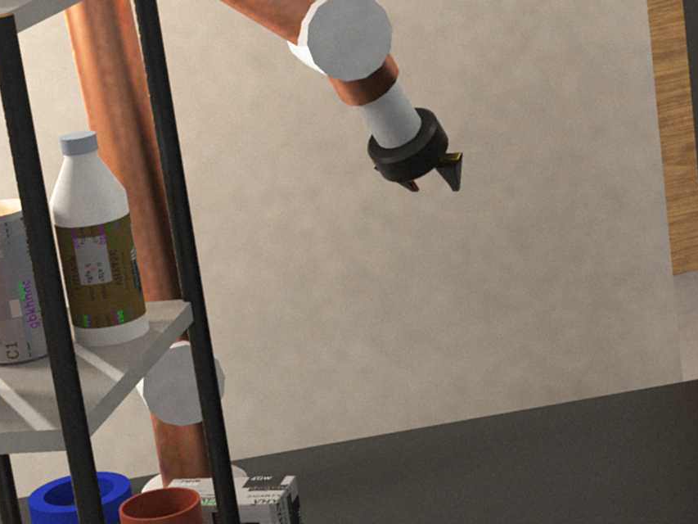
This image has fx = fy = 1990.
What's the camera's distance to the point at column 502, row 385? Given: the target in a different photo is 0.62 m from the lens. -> 2.47 m
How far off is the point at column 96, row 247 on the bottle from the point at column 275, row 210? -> 0.81 m
